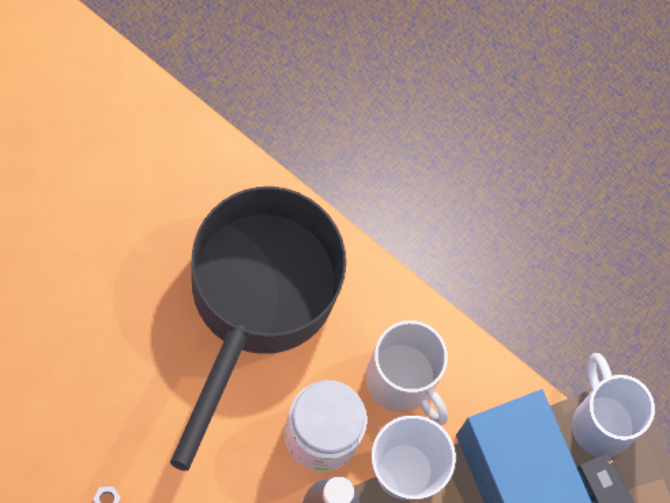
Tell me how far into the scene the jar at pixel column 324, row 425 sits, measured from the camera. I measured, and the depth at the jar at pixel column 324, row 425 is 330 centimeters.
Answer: 330 centimeters.
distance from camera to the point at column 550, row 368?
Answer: 468 centimeters.
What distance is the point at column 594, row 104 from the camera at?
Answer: 484 centimeters.
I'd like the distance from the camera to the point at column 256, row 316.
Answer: 347 centimeters.
